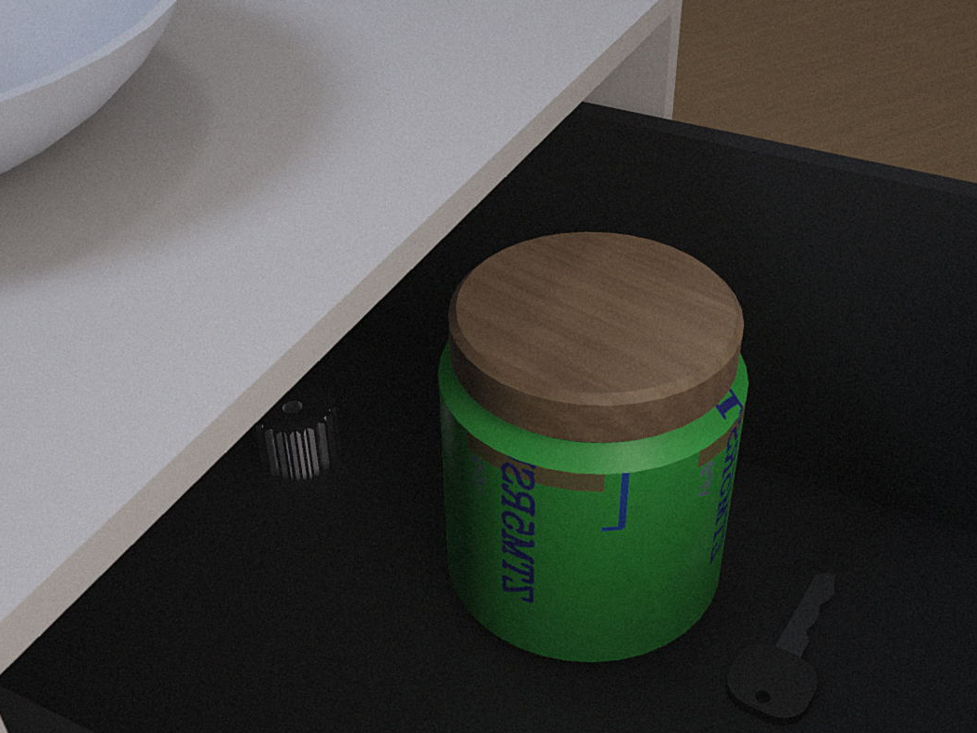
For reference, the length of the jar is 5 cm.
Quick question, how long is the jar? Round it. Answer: 5 cm
